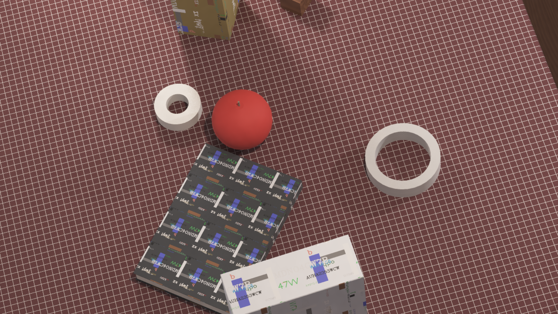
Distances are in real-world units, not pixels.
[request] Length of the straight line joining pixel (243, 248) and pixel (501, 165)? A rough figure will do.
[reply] Around 0.4 metres, point to point.
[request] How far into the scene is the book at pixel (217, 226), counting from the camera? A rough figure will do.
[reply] Roughly 2.5 metres.
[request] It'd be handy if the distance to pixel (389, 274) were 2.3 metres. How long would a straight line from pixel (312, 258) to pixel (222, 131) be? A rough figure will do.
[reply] Estimated: 0.3 metres.
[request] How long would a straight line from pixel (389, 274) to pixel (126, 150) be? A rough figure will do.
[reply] approx 0.4 metres
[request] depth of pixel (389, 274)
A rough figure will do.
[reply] About 2.5 metres from the camera.
